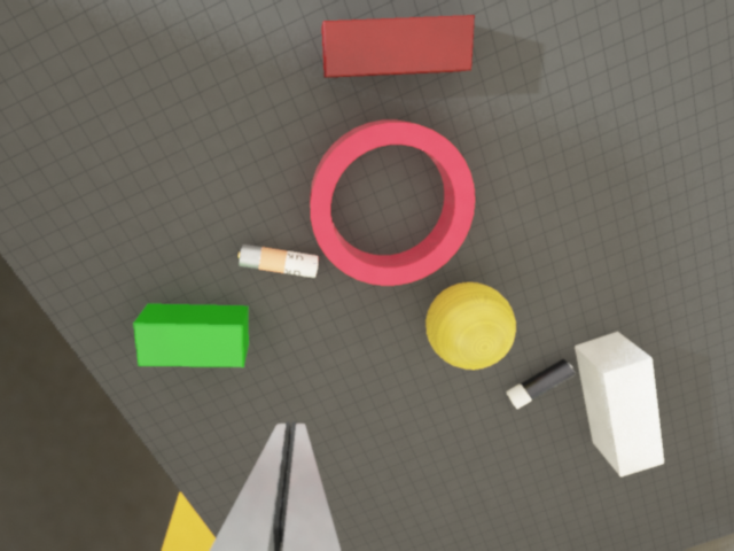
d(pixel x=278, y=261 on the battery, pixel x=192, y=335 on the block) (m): 0.072
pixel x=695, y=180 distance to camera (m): 0.328
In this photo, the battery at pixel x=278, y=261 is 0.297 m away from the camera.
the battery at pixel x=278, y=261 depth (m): 0.297
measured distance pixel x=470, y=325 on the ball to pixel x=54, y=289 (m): 0.271
